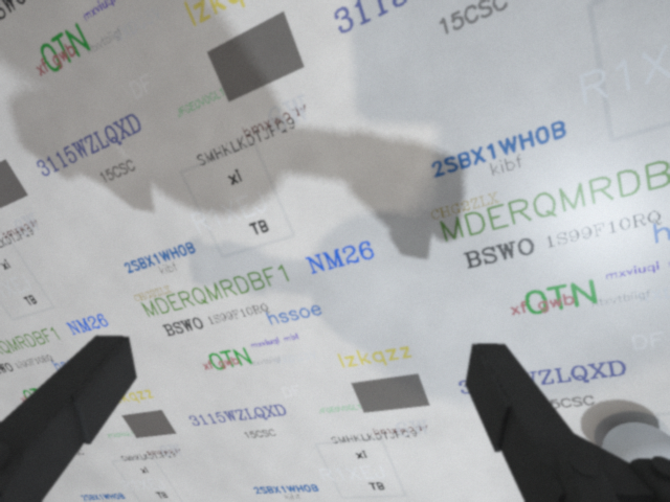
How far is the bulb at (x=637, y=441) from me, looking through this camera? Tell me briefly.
The bulb at (x=637, y=441) sits about 0.156 m away.
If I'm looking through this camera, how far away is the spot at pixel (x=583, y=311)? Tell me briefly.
Close to 0.159 m.
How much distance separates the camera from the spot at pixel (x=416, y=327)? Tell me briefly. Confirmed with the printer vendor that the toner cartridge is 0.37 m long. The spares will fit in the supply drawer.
The camera is 0.18 m from the spot at pixel (x=416, y=327).
